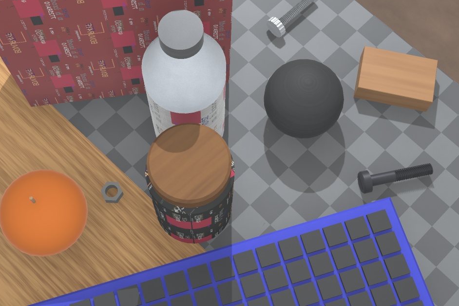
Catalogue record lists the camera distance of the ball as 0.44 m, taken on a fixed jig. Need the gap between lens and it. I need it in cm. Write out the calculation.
Depth = 44.0 cm (your figure)
So the depth is 44.0 cm.
